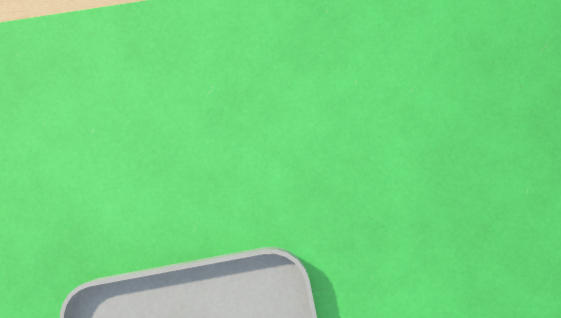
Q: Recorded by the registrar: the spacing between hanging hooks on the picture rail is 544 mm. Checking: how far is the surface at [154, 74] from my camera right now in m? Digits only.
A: 0.383
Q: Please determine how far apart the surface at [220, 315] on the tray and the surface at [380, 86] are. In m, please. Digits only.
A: 0.213
